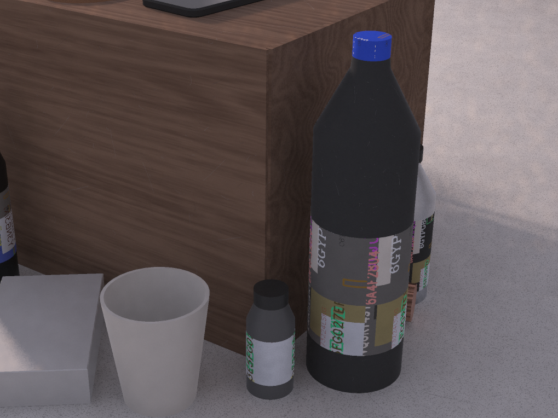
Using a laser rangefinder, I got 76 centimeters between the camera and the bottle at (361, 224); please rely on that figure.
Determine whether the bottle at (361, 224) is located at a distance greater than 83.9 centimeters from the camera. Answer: No.
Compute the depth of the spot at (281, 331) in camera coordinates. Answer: 79.4 centimeters.
